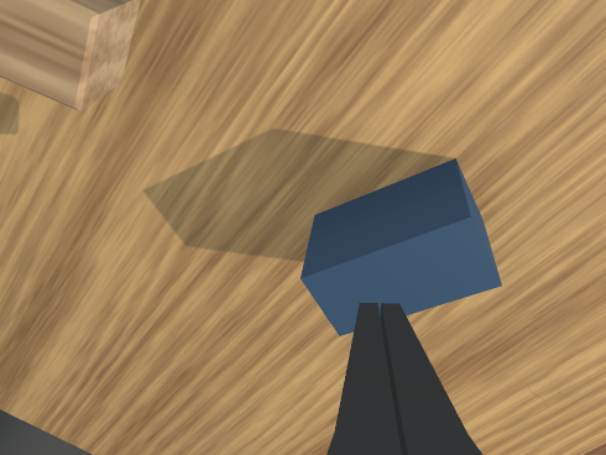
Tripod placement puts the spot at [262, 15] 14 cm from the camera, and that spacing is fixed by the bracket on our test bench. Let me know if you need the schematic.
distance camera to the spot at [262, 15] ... 14 cm
